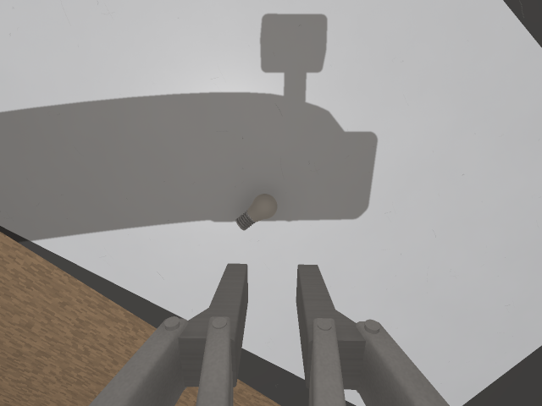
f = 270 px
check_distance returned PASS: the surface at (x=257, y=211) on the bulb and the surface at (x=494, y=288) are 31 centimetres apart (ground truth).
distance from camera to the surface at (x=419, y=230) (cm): 30
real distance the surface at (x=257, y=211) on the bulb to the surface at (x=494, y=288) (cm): 31
